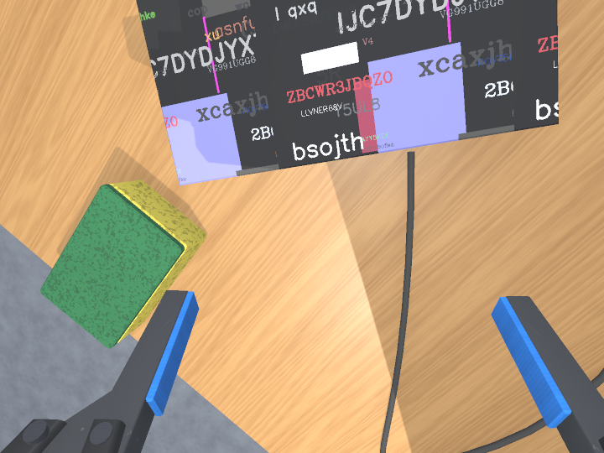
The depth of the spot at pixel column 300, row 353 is 26.4 centimetres.
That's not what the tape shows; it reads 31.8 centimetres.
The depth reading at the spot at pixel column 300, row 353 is 31.8 centimetres.
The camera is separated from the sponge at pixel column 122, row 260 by 27.2 centimetres.
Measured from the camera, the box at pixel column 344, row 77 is 20.5 centimetres away.
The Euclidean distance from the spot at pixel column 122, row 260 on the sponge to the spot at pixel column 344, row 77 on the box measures 21.9 centimetres.
